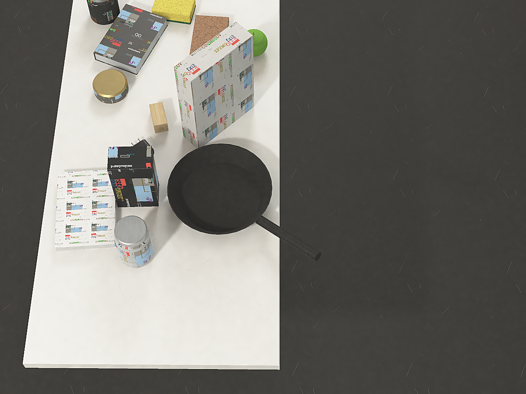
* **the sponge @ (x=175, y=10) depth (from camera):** 2.42 meters
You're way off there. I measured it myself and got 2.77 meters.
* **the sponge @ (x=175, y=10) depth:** 2.77 meters
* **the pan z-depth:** 2.51 meters
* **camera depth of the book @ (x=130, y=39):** 2.73 meters
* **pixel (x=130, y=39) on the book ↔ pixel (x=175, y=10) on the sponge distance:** 0.16 meters
